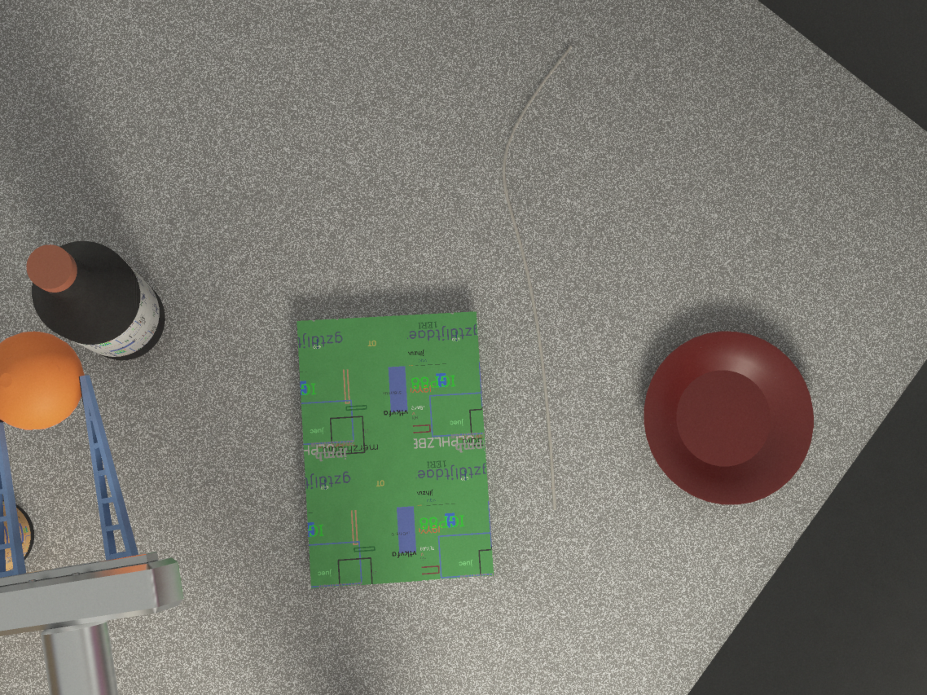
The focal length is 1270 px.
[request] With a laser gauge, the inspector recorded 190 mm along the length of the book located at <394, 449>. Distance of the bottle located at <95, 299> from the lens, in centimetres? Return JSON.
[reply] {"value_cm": 73.8}
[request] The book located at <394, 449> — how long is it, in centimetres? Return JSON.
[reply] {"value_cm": 19}
